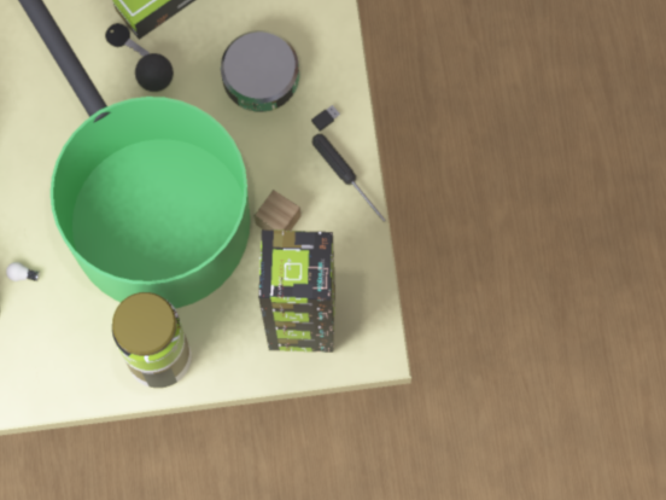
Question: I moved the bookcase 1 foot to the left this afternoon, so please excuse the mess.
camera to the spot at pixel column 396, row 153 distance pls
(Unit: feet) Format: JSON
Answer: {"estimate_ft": 8.9}

